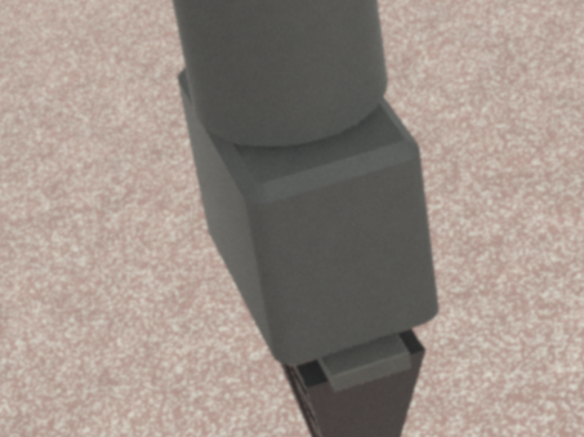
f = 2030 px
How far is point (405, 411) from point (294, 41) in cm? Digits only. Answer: 13.1
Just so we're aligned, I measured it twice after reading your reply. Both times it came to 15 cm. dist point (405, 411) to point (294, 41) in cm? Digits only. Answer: 15
